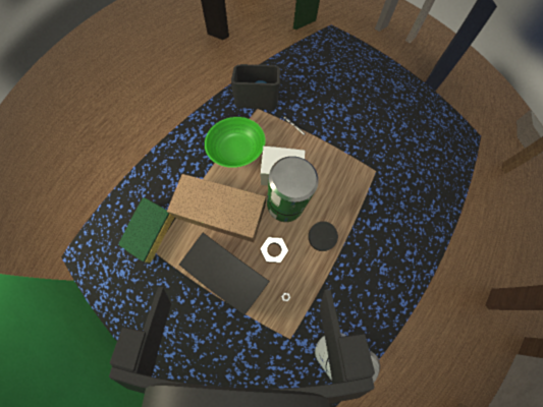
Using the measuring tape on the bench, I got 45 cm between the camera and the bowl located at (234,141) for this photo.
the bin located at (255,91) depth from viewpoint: 43 cm.
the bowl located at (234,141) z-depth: 45 cm.
